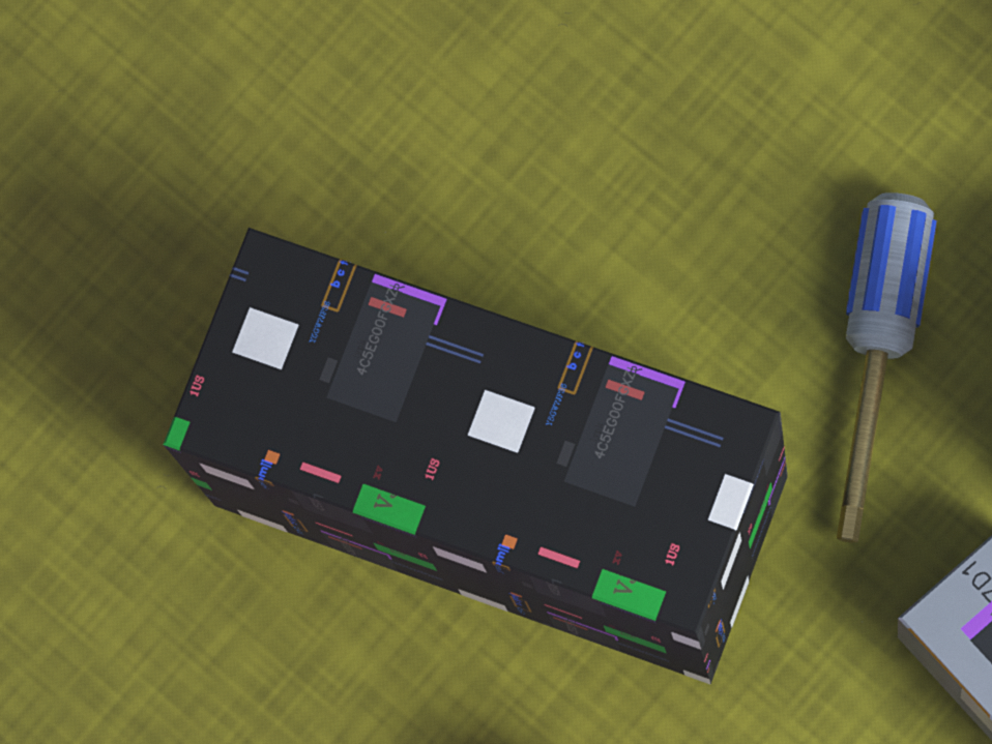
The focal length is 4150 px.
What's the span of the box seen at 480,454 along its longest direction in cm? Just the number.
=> 17.4
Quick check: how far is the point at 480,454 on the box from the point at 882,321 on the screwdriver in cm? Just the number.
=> 14.4
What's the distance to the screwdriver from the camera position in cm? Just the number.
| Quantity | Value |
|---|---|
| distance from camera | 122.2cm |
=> 122.2
